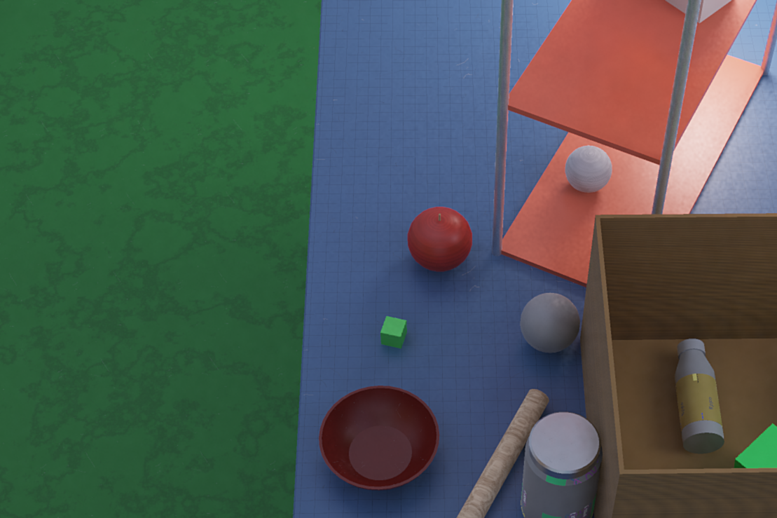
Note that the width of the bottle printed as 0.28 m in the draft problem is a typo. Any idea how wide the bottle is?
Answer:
About 0.04 m across.
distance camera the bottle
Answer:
Around 1.56 m.
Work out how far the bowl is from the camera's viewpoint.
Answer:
1.58 m, roughly.
